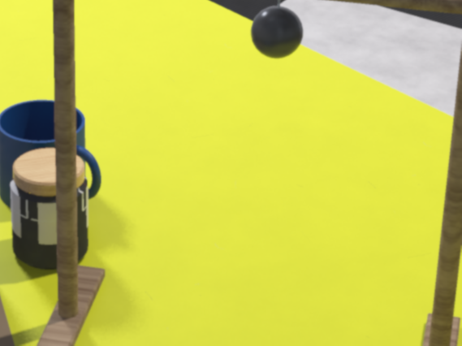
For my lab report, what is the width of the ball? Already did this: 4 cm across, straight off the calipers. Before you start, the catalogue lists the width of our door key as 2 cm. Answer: 4 cm
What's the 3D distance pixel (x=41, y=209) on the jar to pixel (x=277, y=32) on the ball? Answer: 34 cm
